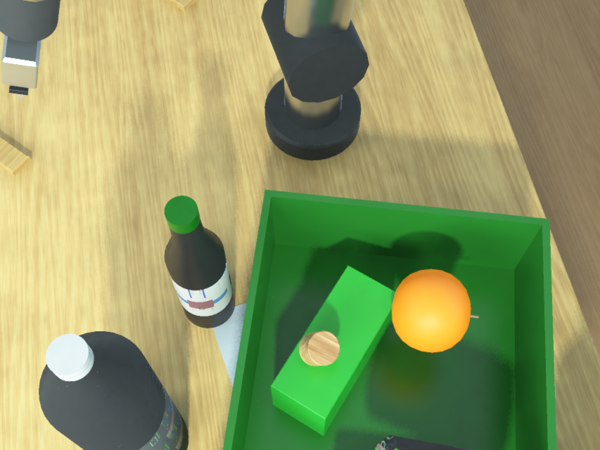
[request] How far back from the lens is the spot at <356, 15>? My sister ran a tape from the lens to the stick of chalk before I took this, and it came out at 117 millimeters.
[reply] 1078 millimeters, roughly.
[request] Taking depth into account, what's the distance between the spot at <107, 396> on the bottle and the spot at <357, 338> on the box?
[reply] About 290 millimeters, straight-line.
